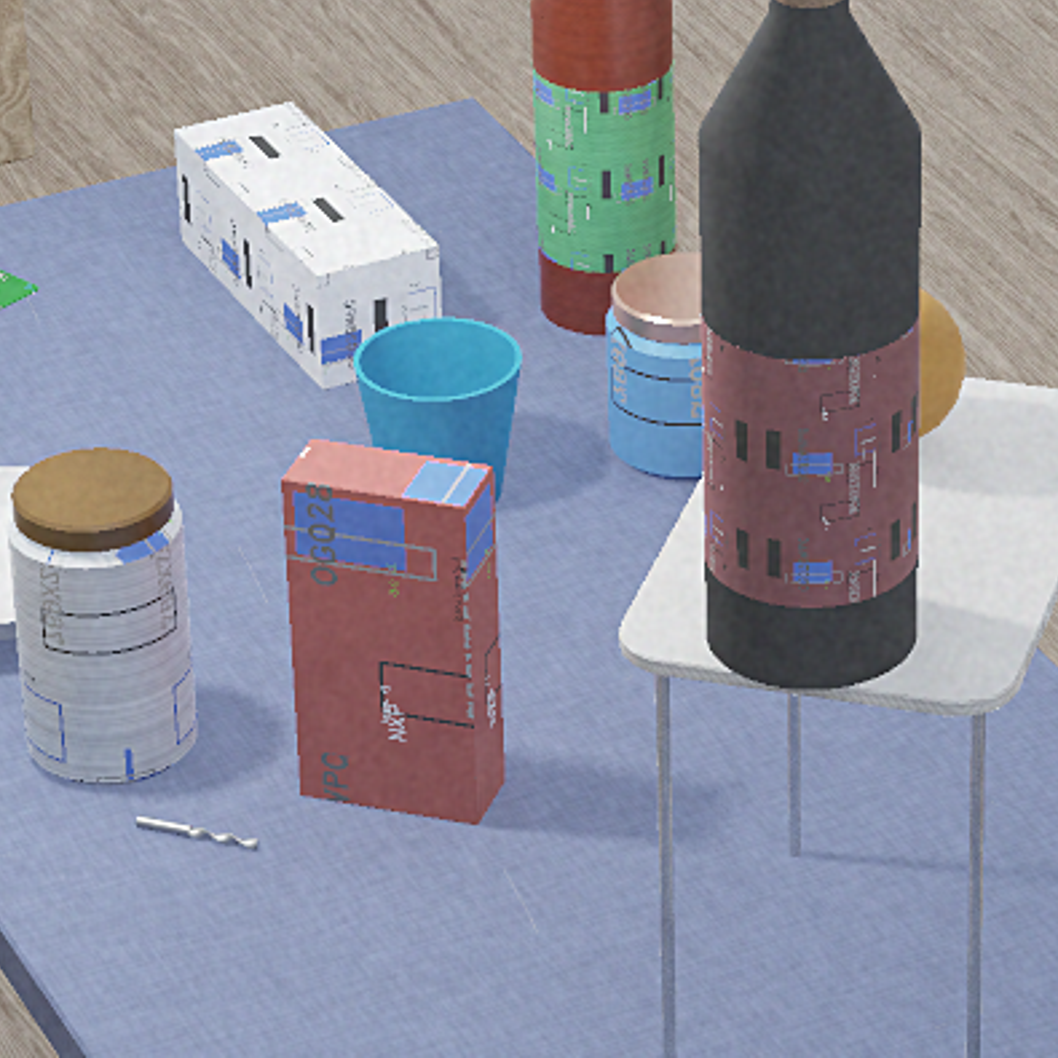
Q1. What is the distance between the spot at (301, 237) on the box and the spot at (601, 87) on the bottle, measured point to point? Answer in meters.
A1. 0.18

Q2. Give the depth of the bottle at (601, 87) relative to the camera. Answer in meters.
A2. 2.91

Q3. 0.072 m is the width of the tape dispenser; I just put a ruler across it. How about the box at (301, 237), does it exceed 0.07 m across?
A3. yes

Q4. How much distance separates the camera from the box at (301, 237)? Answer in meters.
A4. 2.94

